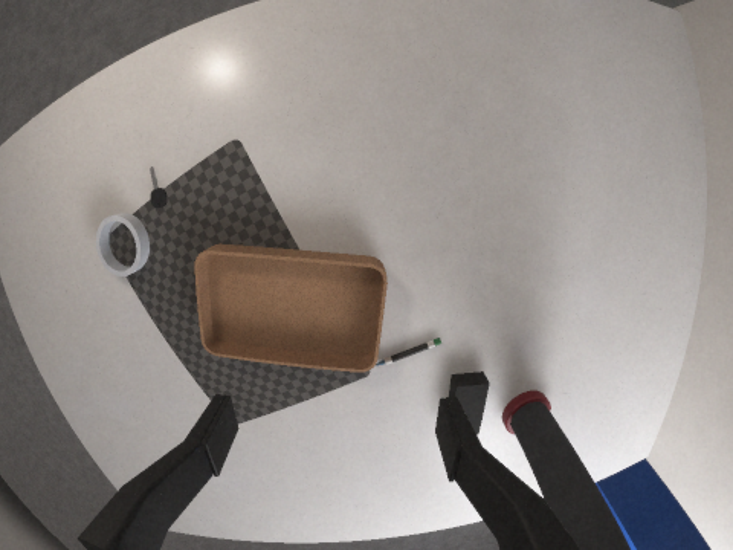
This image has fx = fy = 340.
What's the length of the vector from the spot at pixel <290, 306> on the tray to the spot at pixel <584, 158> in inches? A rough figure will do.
roughly 18 inches
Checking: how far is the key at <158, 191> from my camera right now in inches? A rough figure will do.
roughly 16 inches
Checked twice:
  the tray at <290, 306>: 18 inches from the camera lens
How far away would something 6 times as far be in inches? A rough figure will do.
108 inches
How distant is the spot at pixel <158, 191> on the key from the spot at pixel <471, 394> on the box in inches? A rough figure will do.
roughly 21 inches
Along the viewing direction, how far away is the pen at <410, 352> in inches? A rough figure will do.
roughly 19 inches
